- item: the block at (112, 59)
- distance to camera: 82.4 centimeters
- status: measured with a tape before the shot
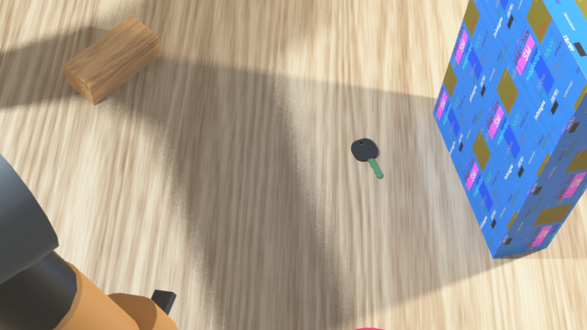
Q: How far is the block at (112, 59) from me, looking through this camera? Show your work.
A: Depth ~ 82.4 cm (as stated)
So the depth is 82.4 cm.
